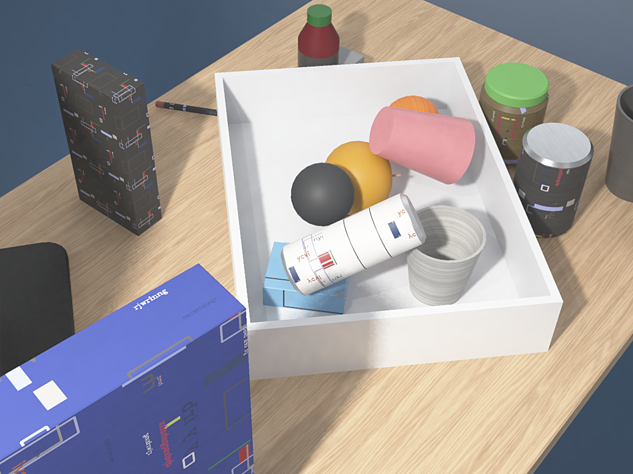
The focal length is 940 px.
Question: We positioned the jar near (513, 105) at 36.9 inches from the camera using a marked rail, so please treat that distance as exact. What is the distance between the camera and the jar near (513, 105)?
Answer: 36.9 inches

